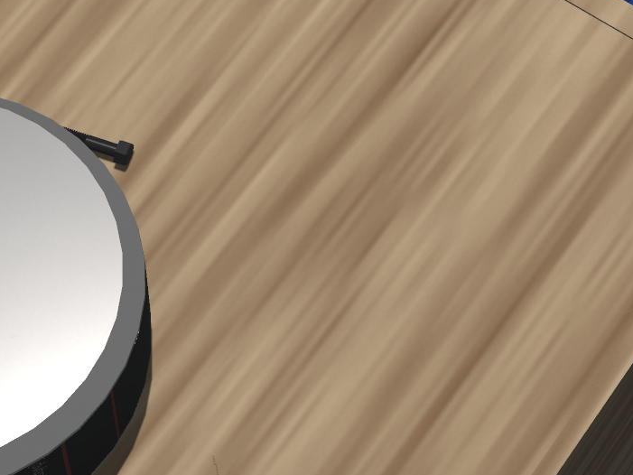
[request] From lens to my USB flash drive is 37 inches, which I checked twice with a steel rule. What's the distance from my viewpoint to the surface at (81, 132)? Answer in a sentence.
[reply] The range from the camera to the surface at (81, 132) is 19.3 inches.
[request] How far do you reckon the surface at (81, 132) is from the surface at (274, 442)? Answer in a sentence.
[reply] The 3D distance between the surface at (81, 132) and the surface at (274, 442) comes to 3.2 inches.
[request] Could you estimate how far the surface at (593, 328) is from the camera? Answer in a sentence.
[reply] The distance between the lens and the surface at (593, 328) is 18.6 inches.
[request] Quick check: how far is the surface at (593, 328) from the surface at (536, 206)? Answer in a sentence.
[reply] Measured in 3D, the distance from the surface at (593, 328) to the surface at (536, 206) is 1.2 inches.
